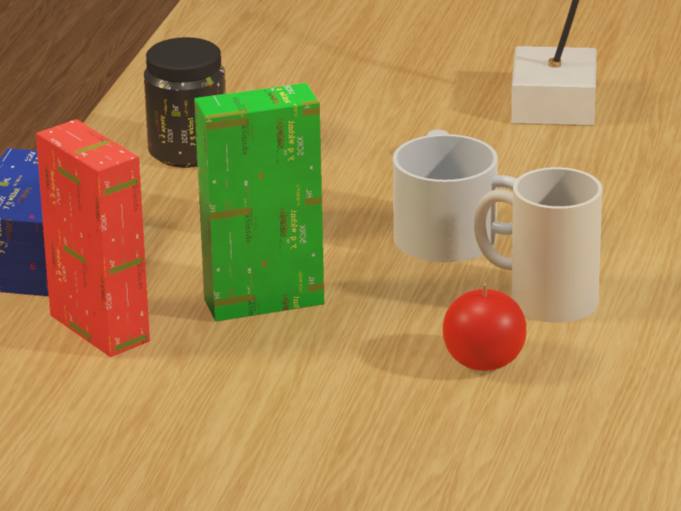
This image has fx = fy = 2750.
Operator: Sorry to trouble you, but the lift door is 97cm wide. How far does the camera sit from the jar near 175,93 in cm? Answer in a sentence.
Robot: It's about 239cm away.
